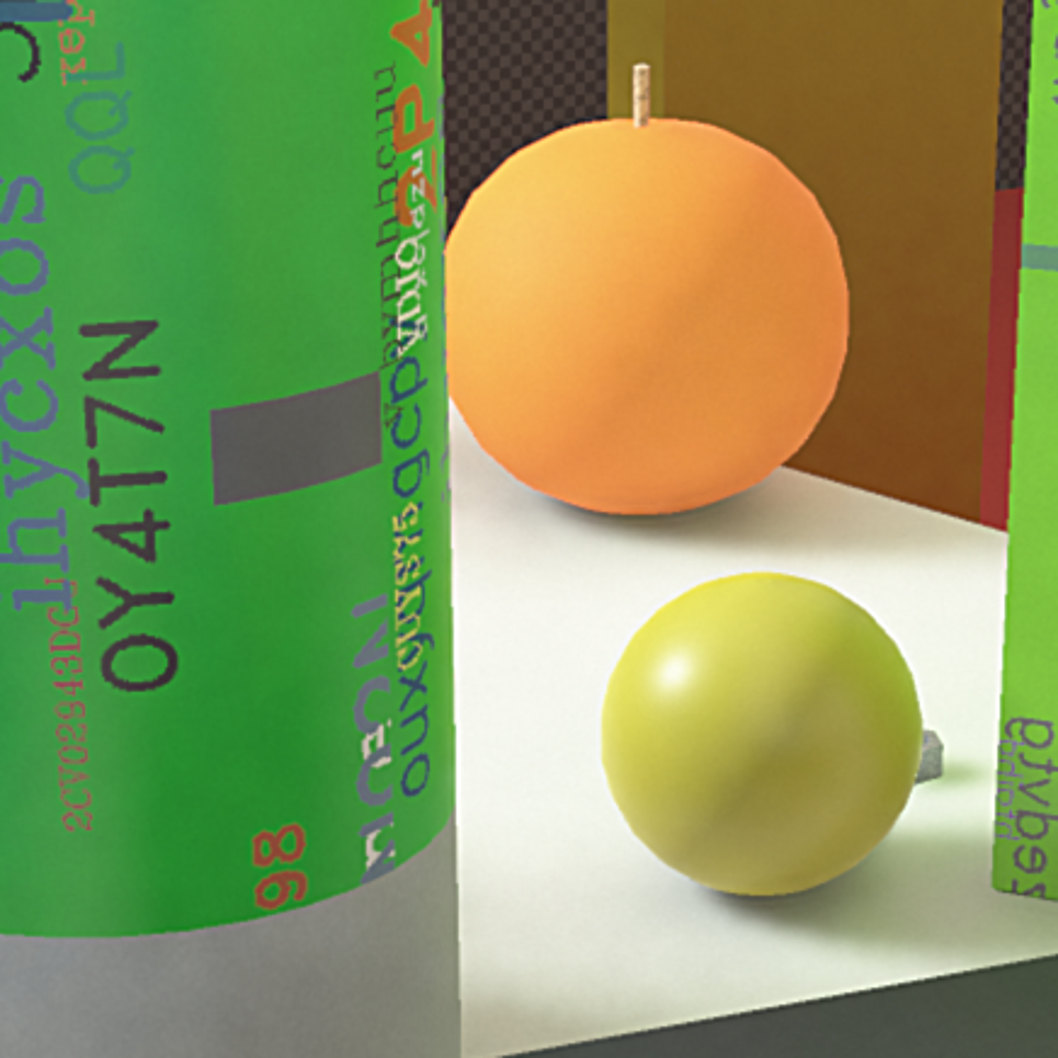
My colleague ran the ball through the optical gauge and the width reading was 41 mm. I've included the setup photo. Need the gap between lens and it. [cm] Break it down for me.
Physical size: about 4.1 cm (as stated)
Edges: (647, 846), (874, 620)
Size in pixels = sqrt((874 - 647)^2 + (846 - 620)^2) = 320 px
Focal length: about 3460 px
Distance from the camera = focal length * physical size / size in pixels = 3460 * 4.1 / 320 = 44.3 cm
